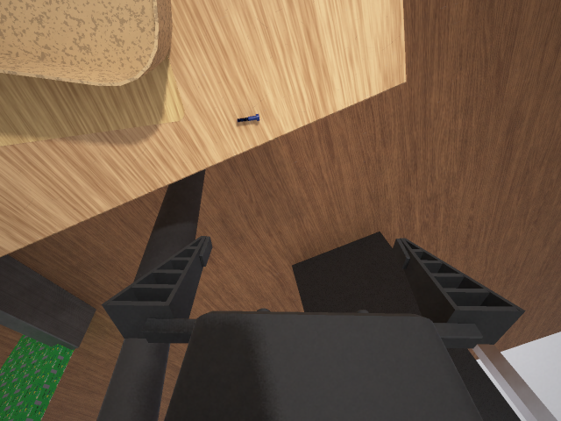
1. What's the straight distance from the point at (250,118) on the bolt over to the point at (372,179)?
113.8 centimetres.
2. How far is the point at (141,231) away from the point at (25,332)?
70.5 centimetres.
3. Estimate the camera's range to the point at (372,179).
130.3 centimetres.
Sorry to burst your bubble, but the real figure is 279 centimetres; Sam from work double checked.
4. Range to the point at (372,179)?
279 centimetres.
